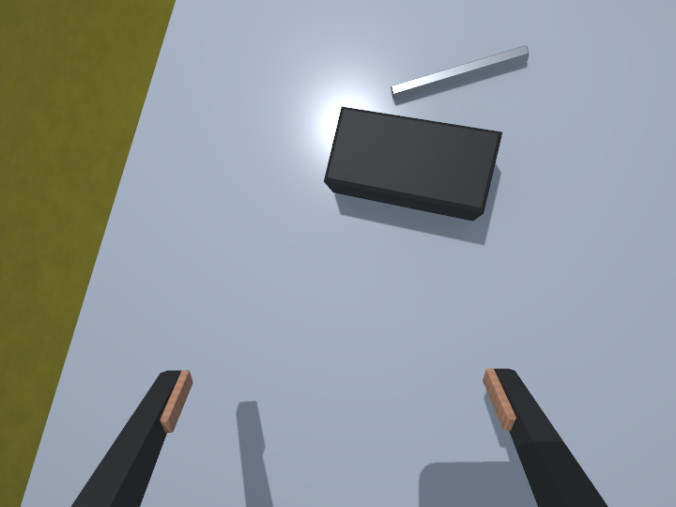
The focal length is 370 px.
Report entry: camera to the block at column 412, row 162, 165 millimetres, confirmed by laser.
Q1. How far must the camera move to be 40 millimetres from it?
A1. That would be 125 millimetres.

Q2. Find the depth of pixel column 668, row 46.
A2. 175 millimetres from the camera.

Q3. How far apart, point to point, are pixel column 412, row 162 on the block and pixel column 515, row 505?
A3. I get 170 millimetres.

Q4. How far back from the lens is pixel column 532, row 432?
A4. 121 millimetres.

